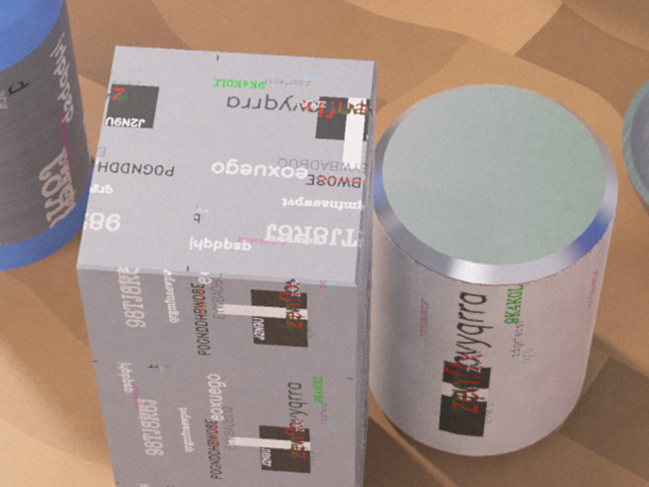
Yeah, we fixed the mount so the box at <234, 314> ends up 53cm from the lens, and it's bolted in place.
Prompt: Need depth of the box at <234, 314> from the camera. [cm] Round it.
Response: 53

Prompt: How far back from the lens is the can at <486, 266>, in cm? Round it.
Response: 61

